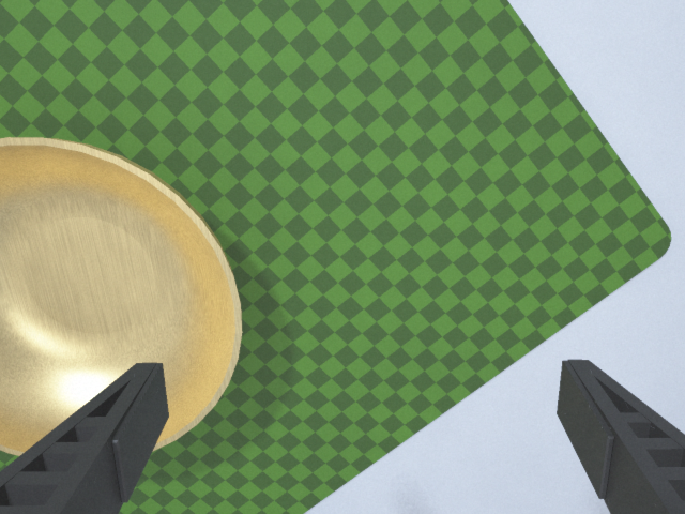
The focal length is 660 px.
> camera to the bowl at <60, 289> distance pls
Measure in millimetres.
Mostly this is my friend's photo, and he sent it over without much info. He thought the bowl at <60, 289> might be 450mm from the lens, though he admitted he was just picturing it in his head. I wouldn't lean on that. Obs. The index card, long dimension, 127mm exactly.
336 mm
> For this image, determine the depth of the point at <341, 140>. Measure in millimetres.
313 mm
